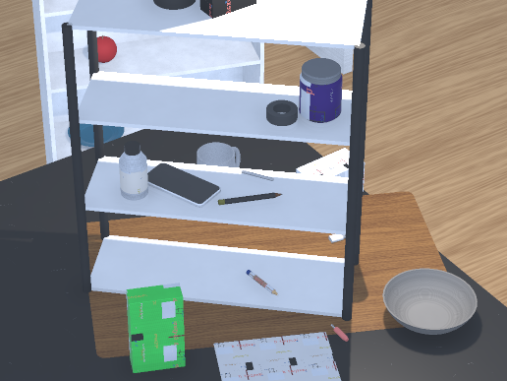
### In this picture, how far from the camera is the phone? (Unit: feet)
9.4 ft

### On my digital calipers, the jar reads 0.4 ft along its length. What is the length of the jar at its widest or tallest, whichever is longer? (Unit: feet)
0.4 ft

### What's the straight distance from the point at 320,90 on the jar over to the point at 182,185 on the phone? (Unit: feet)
1.3 ft

